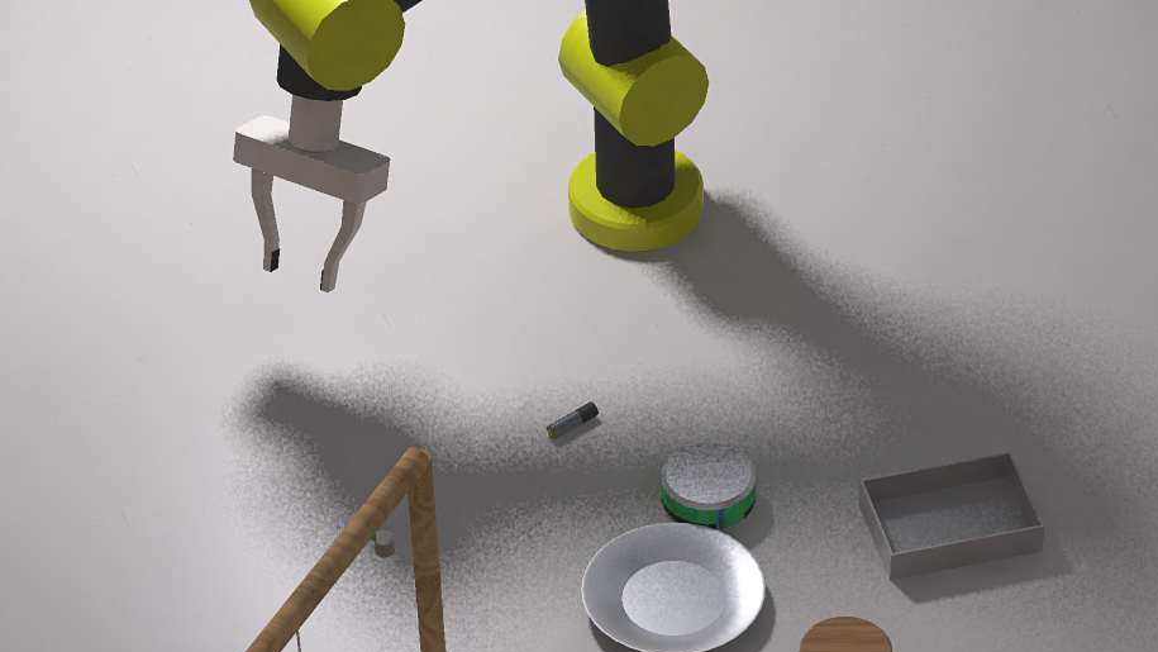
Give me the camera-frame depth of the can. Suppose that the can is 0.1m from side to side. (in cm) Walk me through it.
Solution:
Physical span ~ 10.0 cm (from the question)
Edges: (661, 486), (754, 486)
Span in pixels = 754 - 661 = 93 px
Focal length ~ 3840 px
Depth = focal length * physical span / span in pixels = 3840 * 10.0 / 93 = 412.9 cm
